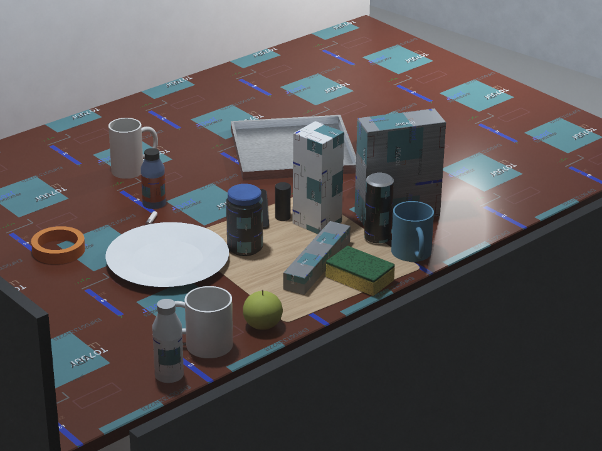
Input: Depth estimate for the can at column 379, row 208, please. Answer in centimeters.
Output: About 290 cm.
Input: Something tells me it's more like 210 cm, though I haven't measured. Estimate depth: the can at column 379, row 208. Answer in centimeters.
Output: About 290 cm.
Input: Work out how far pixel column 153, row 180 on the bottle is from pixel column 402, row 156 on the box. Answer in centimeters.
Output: About 50 cm.
